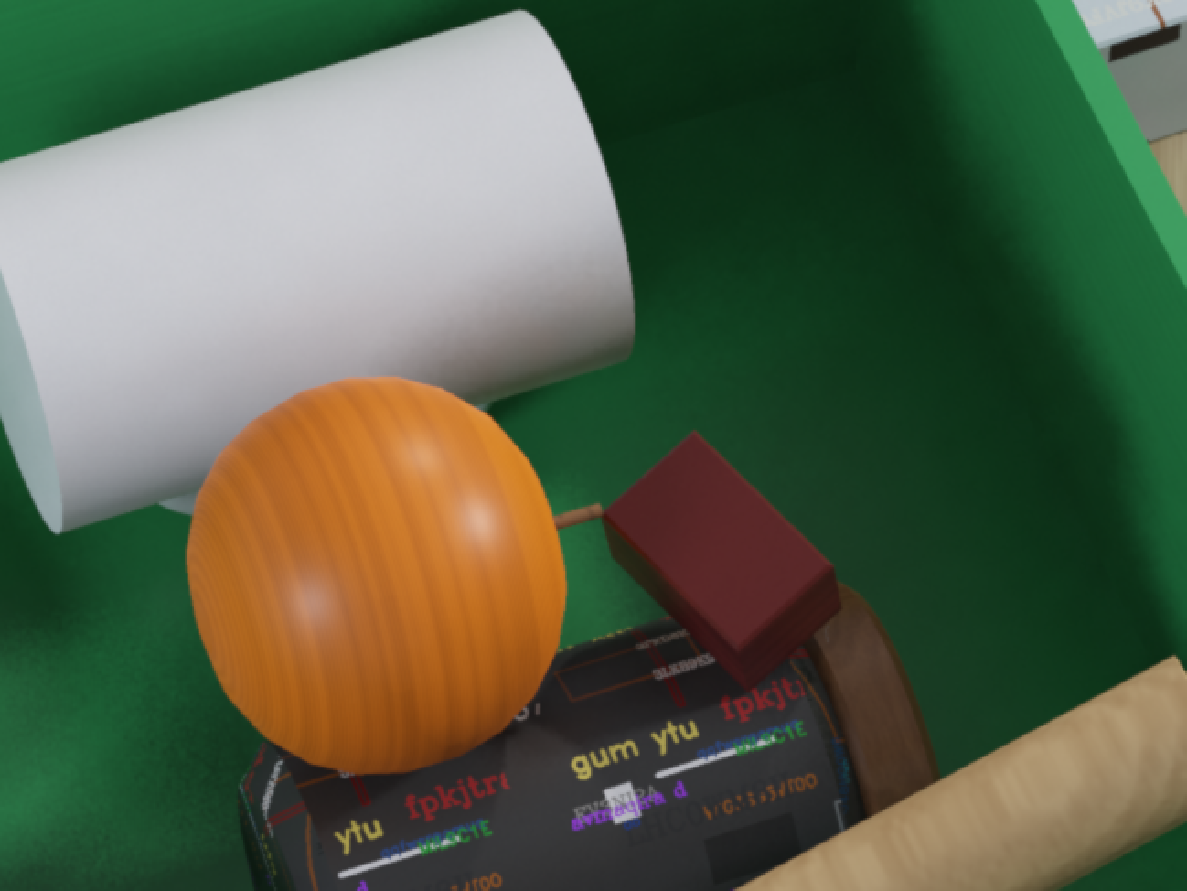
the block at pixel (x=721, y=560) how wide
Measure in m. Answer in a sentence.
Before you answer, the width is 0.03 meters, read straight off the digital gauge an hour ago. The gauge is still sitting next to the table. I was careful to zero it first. The true width of the block at pixel (x=721, y=560) is 0.03 meters.
